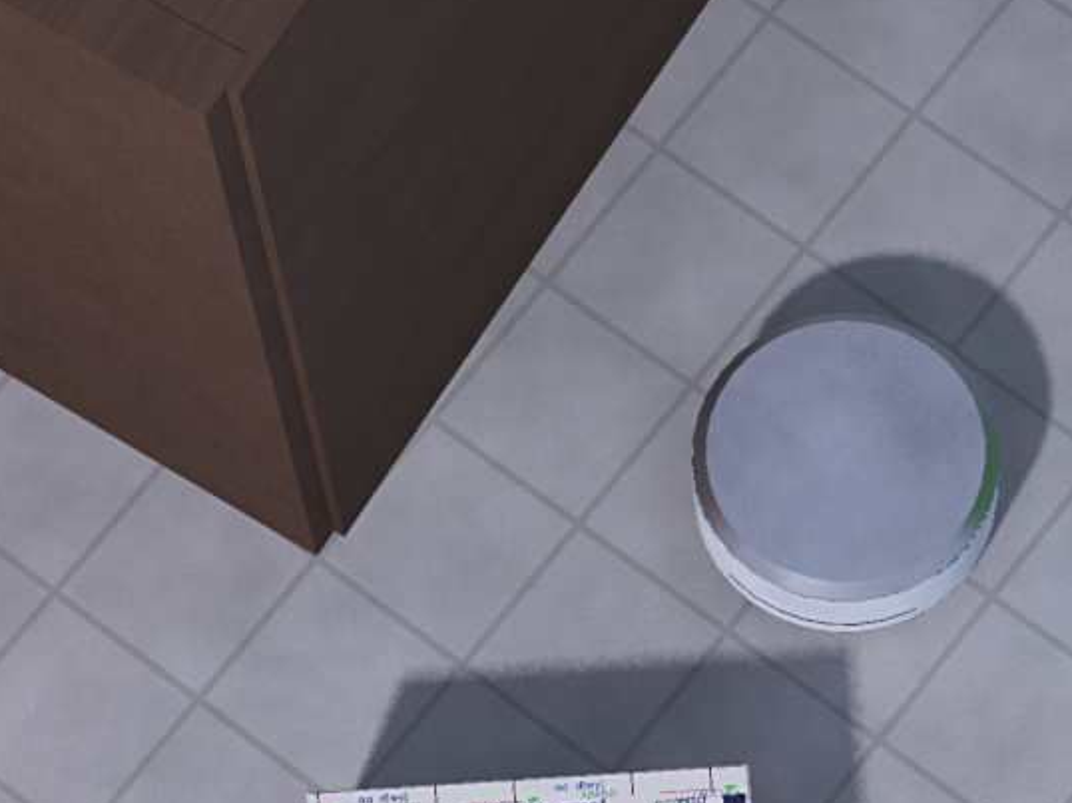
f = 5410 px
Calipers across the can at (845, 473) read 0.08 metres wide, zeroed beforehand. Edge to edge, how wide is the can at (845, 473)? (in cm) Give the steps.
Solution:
Physical span: about 8.0 cm, as given
So the width is 8.0 cm.
